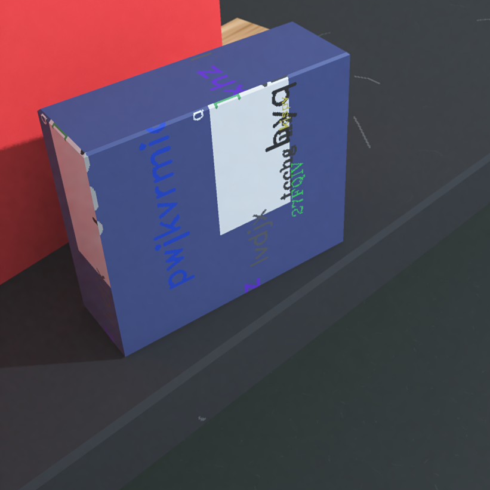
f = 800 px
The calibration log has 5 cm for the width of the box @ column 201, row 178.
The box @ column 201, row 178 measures 5 cm across.
